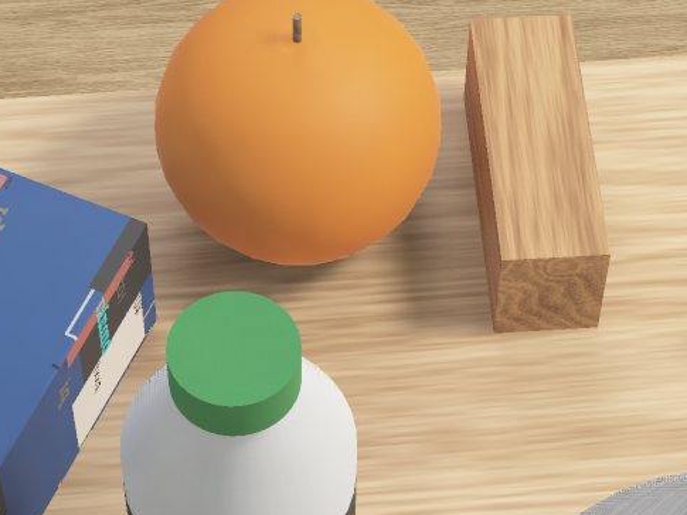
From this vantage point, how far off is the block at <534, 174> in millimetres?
687 millimeters.

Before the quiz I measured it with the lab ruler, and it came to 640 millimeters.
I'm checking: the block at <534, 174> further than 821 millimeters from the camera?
No.

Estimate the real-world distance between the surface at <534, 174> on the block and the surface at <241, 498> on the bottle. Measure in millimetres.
164 millimeters.

